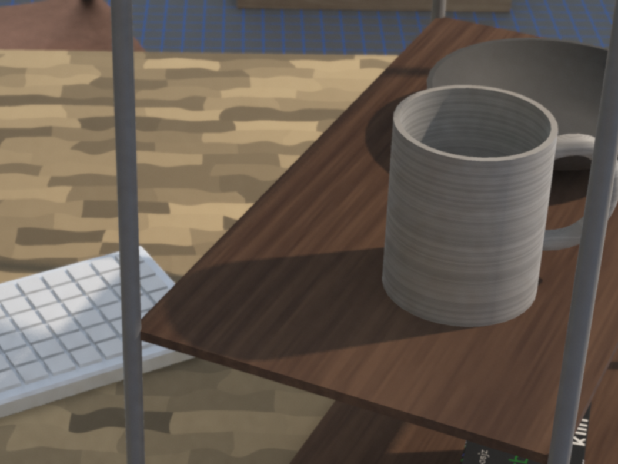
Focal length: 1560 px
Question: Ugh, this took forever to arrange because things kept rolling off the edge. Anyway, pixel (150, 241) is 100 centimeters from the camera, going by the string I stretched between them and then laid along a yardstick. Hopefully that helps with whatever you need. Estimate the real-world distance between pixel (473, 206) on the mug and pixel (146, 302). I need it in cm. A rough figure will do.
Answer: 38 centimeters

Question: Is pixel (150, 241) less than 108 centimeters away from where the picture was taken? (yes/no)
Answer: yes

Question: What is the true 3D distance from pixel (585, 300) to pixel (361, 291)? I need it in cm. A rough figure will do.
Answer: 14 centimeters

